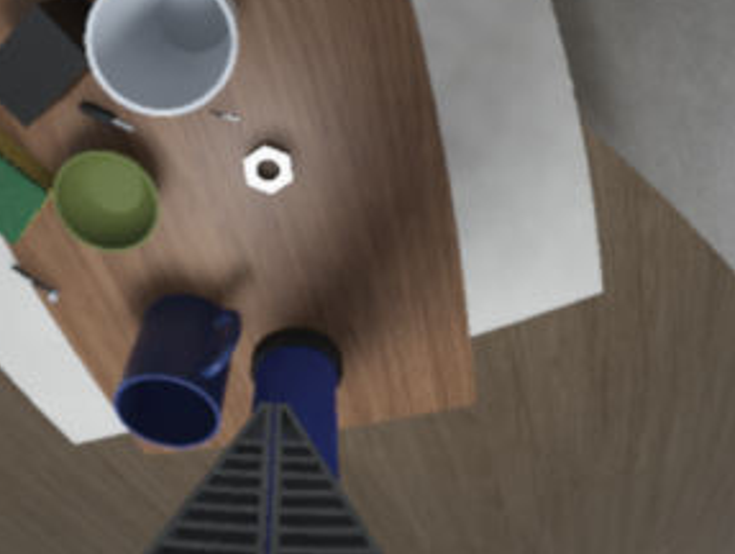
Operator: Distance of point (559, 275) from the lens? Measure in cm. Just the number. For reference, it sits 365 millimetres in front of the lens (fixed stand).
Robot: 36.5
